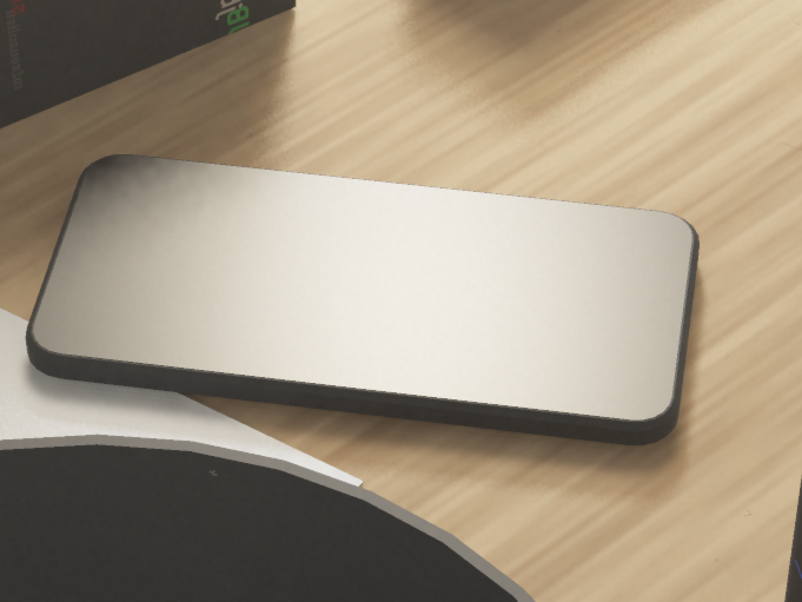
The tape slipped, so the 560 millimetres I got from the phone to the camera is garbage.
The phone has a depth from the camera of 747 millimetres.
